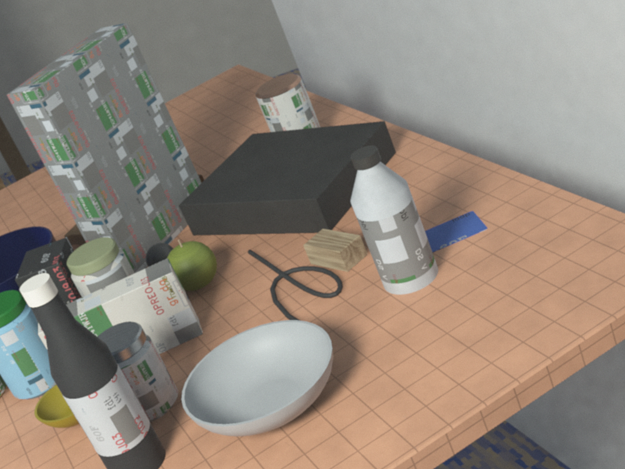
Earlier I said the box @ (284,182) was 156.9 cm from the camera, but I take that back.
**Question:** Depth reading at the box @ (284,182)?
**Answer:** approximately 139.8 cm

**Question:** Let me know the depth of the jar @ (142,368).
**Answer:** approximately 108.9 cm

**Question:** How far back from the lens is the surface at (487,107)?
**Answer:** approximately 154.9 cm

